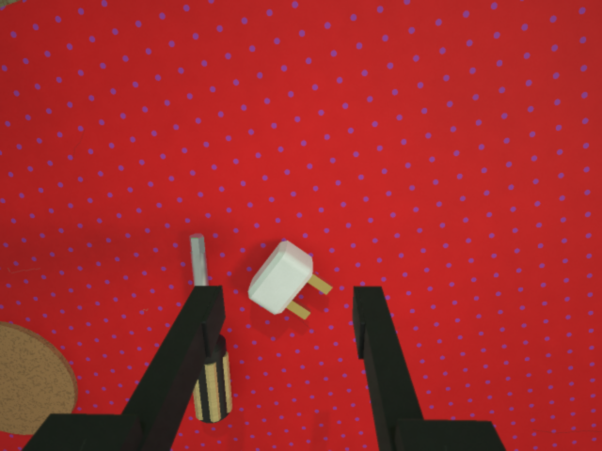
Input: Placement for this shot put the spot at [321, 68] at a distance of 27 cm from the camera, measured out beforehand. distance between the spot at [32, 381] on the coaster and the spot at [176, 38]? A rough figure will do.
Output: 35 cm
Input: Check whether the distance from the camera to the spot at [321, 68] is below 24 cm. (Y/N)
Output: N
